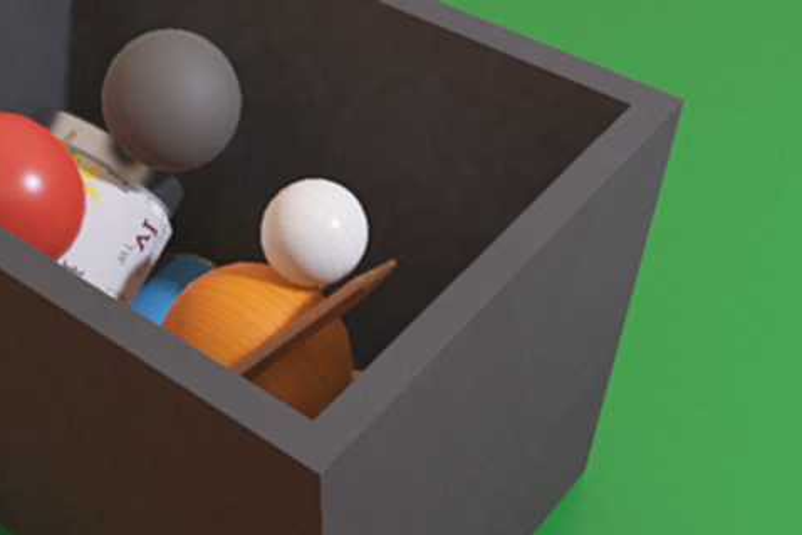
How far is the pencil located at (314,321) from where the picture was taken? 44.2 centimeters
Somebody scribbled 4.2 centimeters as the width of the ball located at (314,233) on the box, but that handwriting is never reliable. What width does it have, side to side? 4 centimeters
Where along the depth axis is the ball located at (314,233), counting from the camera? 44.4 centimeters
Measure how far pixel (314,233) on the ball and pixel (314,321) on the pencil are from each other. 3.3 centimeters
